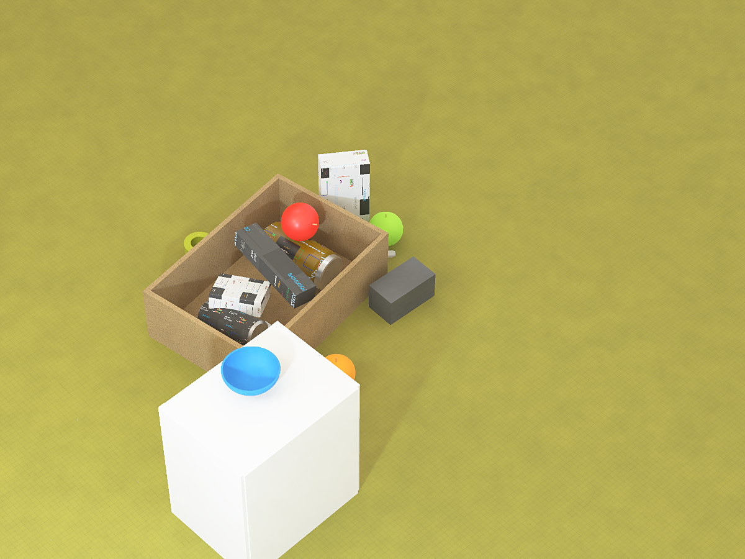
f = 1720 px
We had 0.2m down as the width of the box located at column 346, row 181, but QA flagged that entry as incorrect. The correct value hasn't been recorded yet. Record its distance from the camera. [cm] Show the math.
Actual size ~ 9.5 cm
Edge pixels: (318, 186), (369, 186)
Size in the image = 369 - 318 = 51 px
Distance from the camera = focal length * actual size / size in the image = 1720 * 9.5 / 51 = 320.4 cm
